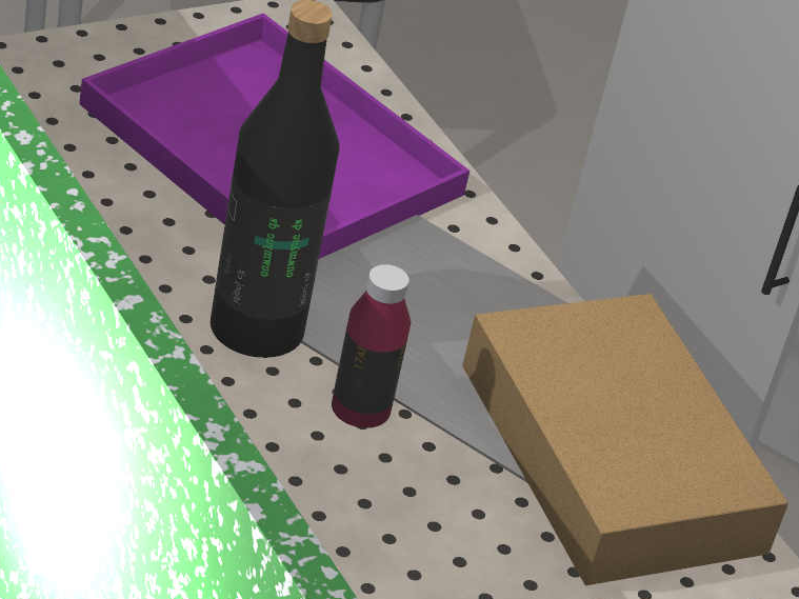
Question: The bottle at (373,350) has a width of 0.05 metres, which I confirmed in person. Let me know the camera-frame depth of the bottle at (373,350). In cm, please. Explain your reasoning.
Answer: Actual span ≈ 5.0 cm (as stated)
Opposite edges: (345, 339), (403, 352)
Apparent span = √((403 − 345)² + (352 − 339)²) = 59 px
Focal length ≈ 2450 px
Depth = focal length × actual span ÷ apparent span = 2450 × 5.0 ÷ 59 = 207.6 cm
